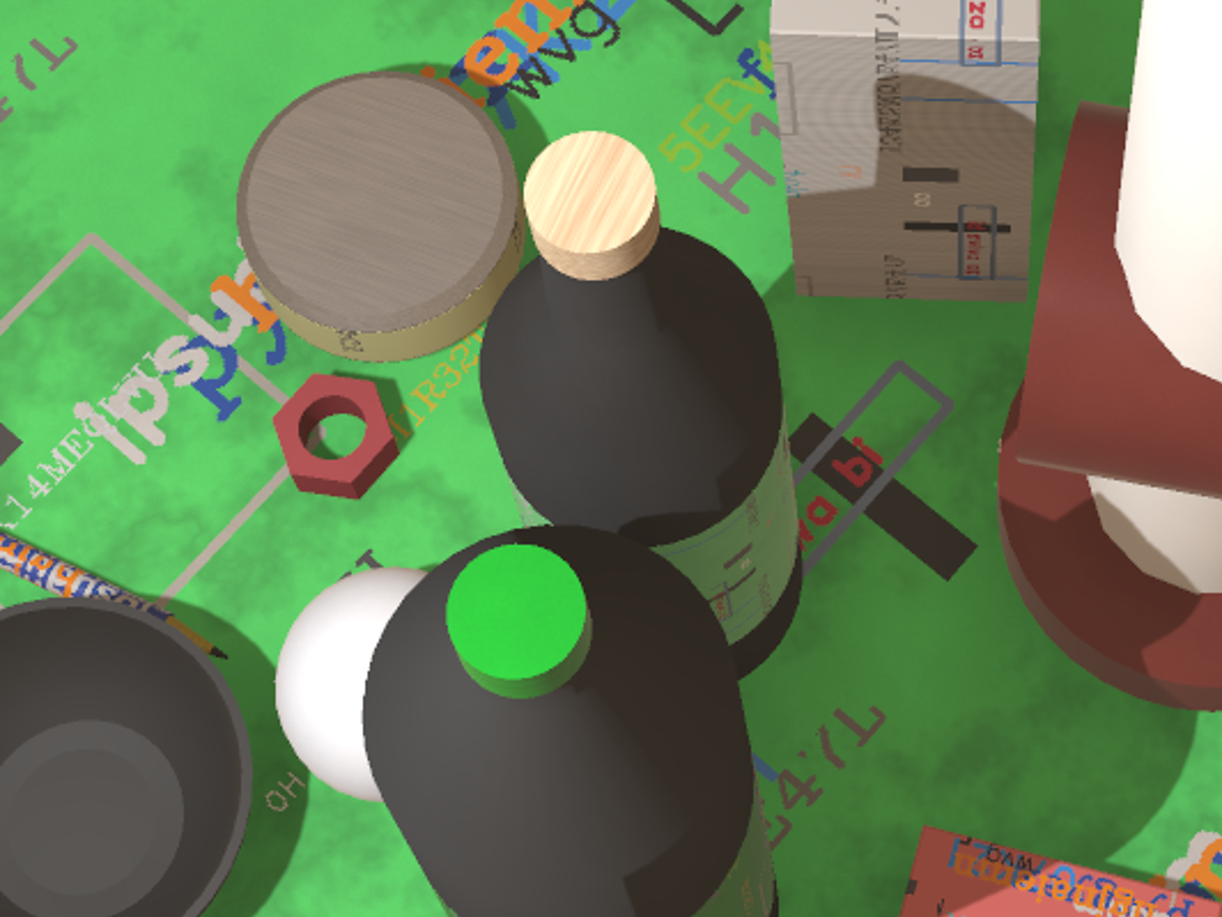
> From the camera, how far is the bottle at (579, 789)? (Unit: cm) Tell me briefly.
It's roughly 88 cm from the lens.
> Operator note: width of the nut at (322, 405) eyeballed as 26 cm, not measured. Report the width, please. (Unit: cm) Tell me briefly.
3 cm
